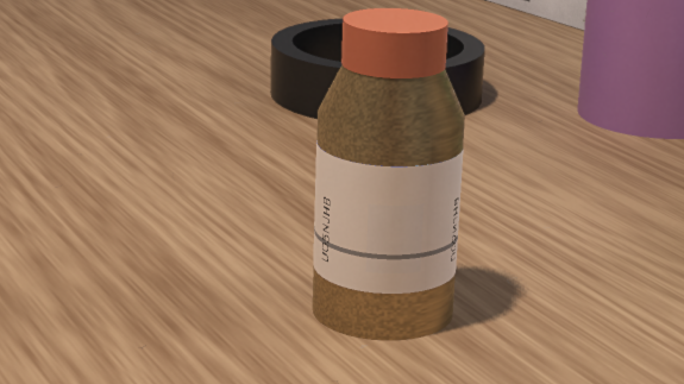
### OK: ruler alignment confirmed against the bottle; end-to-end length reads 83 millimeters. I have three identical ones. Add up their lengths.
249 millimeters

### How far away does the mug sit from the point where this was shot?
Roughly 545 millimeters

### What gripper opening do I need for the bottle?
Roughly 36 millimeters

